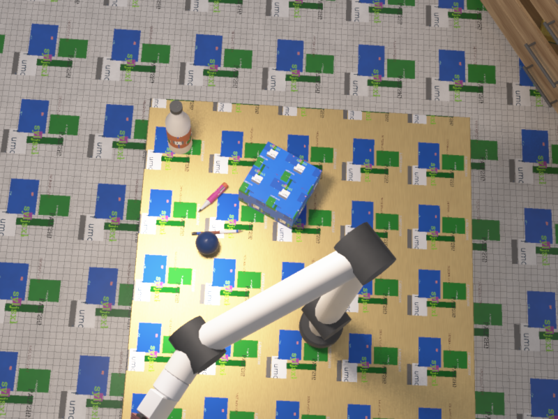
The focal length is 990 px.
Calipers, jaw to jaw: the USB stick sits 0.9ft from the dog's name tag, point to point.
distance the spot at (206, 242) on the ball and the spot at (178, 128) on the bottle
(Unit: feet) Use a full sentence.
Measured in 3D, the distance from the spot at (206, 242) on the ball to the spot at (178, 128) on the bottle is 0.9ft.
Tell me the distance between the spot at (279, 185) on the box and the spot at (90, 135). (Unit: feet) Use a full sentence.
Taking depth into account, the spot at (279, 185) on the box and the spot at (90, 135) are 3.4ft apart.
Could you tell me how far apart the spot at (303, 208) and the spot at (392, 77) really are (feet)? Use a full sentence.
In the real scene, the spot at (303, 208) and the spot at (392, 77) are separated by 3.4ft, point to point.
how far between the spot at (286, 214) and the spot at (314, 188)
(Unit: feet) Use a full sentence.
The vector from the spot at (286, 214) to the spot at (314, 188) has a length of 0.5ft.
